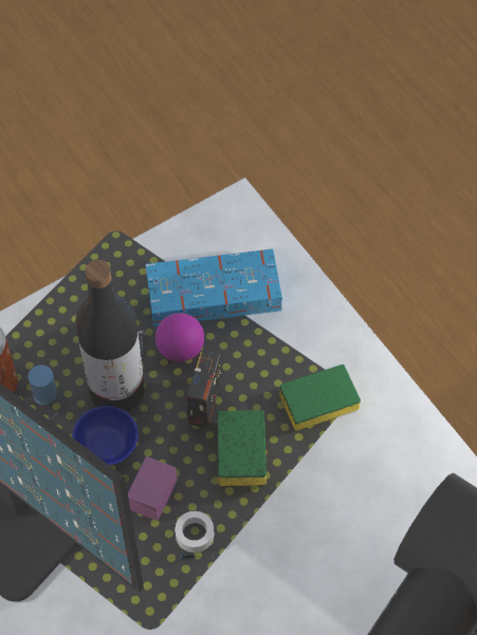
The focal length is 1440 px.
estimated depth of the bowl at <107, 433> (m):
1.93
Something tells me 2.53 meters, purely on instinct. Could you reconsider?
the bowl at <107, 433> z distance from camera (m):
1.93
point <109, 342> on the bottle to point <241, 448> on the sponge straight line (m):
0.24
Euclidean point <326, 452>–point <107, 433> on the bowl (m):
0.29
